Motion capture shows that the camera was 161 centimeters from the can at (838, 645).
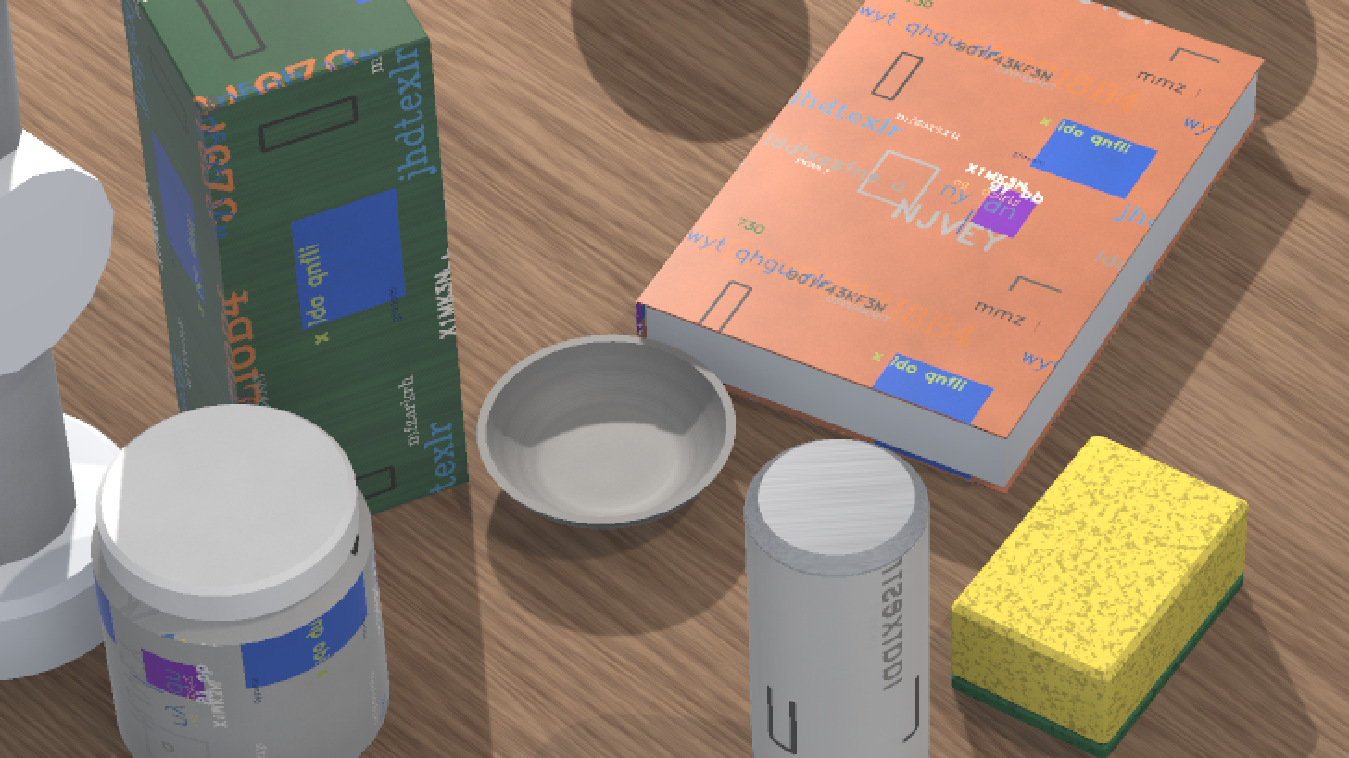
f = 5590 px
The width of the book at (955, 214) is 14 centimeters.
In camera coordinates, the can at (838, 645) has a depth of 161 centimeters.
